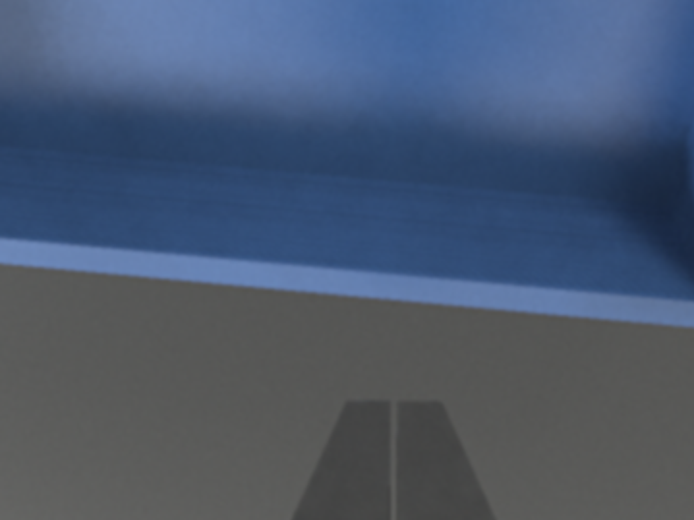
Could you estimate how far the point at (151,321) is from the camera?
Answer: around 168 mm
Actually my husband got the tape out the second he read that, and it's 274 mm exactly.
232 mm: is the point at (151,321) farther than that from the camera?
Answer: yes
